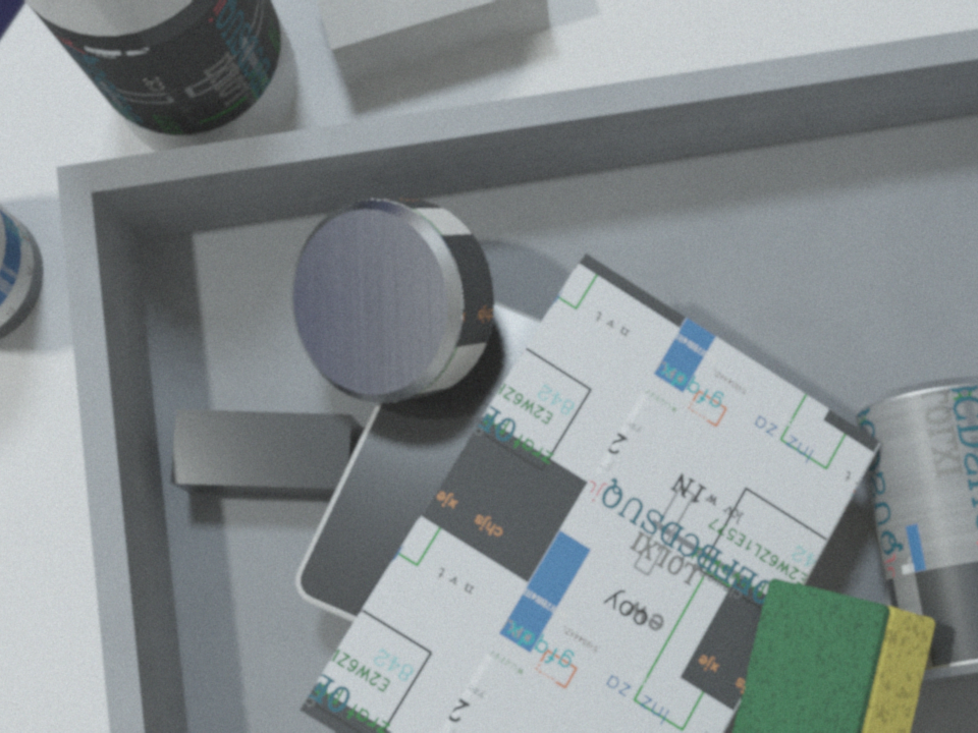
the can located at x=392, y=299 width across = 88 mm
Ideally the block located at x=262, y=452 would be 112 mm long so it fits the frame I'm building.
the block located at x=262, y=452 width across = 37 mm
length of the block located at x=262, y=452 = 78 mm
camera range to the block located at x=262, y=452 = 752 mm
